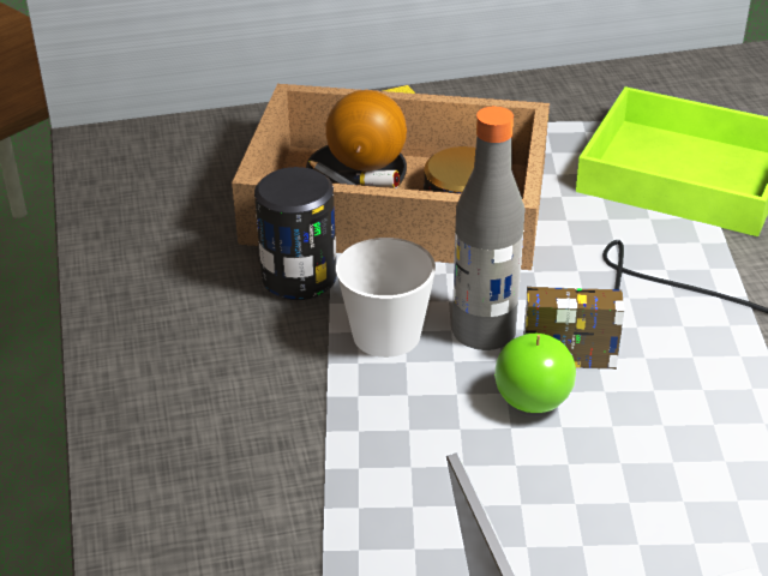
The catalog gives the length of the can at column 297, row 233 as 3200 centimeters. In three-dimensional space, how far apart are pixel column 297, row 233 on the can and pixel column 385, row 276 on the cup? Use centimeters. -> ~9.2 centimeters.
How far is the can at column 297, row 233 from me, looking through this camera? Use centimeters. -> ~118.6 centimeters.
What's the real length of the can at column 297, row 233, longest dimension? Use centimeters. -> Roughly 12.6 centimeters. The 3200 centimeters figure must have the wrong number or unit.
